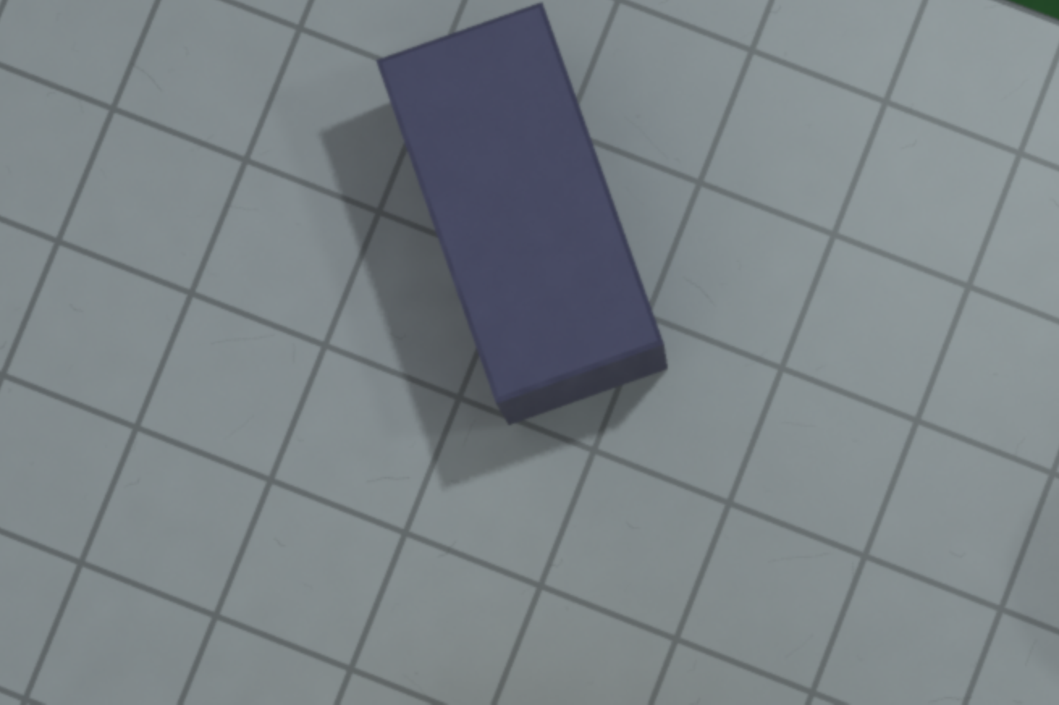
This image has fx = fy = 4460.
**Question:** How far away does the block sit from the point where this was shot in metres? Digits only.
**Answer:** 1.114

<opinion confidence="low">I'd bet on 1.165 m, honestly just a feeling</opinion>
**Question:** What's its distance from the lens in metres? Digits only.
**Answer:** 1.114

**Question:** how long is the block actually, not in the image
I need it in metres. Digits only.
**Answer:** 0.101

